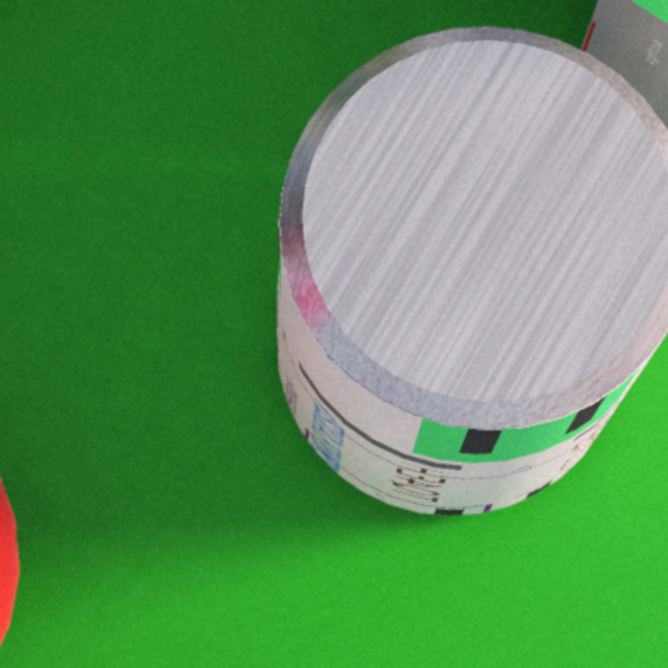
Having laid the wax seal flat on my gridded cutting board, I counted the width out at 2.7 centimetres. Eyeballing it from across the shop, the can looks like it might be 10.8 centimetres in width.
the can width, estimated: 7.2 centimetres
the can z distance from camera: 46.4 centimetres
